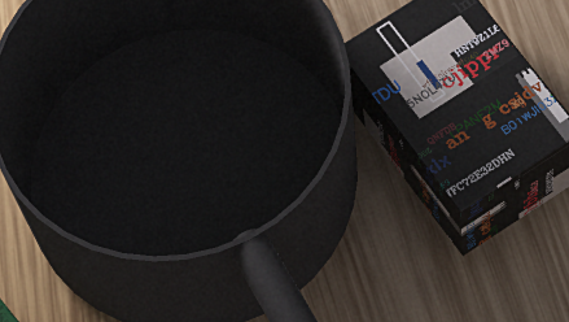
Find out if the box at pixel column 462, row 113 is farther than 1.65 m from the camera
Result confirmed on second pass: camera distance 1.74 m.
Yes.
